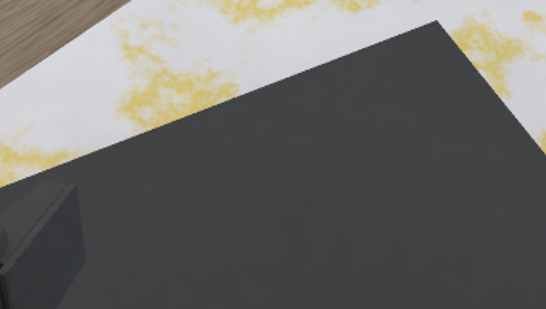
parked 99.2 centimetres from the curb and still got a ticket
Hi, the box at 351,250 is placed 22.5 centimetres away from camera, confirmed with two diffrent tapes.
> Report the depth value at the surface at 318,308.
21.6 centimetres.
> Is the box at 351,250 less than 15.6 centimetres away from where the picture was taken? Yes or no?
No.
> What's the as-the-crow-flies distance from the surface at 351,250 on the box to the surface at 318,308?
1.9 centimetres.
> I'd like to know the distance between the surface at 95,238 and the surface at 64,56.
11 centimetres.
